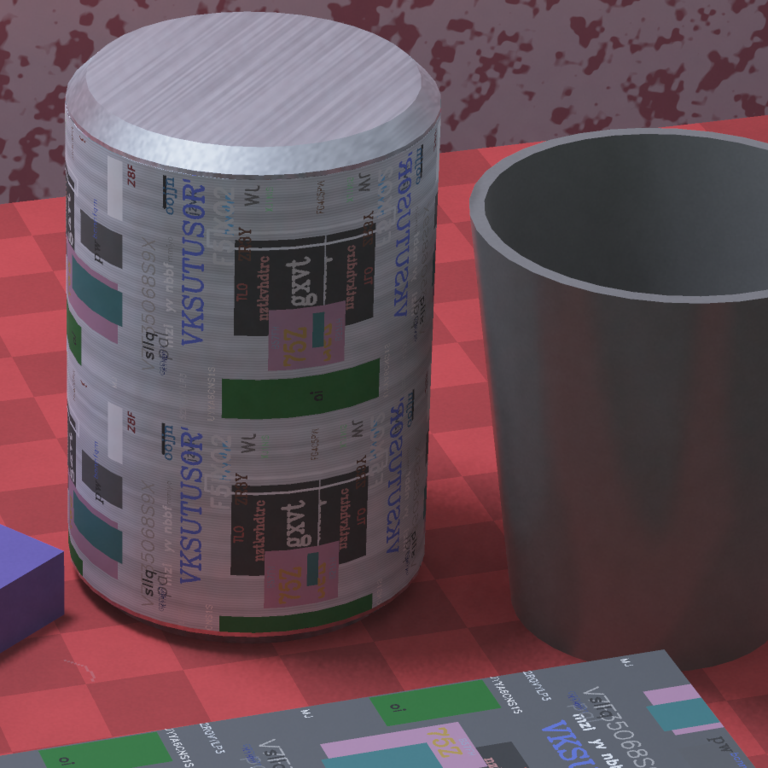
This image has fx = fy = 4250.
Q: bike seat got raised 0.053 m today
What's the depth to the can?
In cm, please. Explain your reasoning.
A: Physical size ≈ 7.3 cm
Opposite edges: (66, 327), (432, 327)
Apparent size = 432 - 66 = 366 px
Depth = focal length × physical size / apparent size = 4250 × 7.3 / 366 = 84.8 cm
